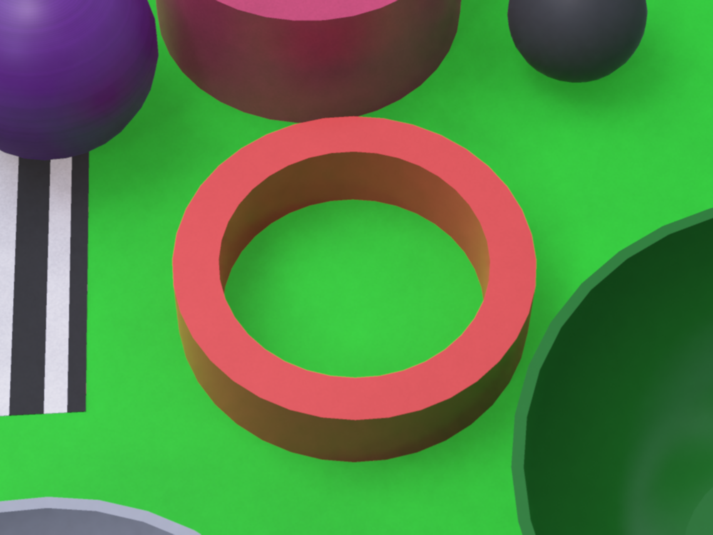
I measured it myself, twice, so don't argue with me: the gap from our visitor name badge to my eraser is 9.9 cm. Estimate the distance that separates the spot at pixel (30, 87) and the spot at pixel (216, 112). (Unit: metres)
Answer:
0.077
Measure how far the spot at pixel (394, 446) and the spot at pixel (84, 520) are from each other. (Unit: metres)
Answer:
0.093
